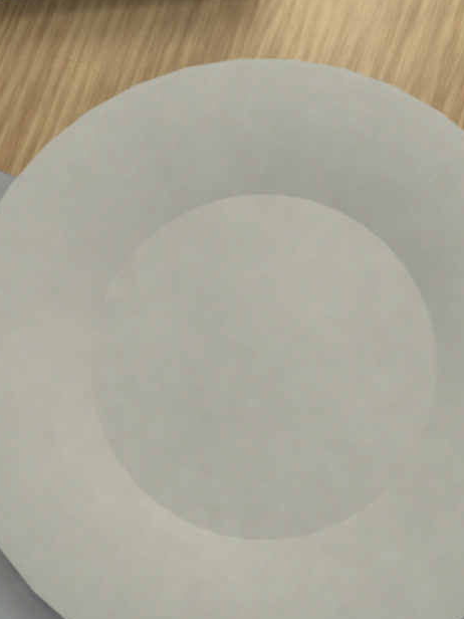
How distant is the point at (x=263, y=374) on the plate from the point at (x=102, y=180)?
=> About 86 mm
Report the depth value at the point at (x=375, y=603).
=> About 243 mm
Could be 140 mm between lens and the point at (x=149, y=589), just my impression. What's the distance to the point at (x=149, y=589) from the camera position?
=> About 247 mm
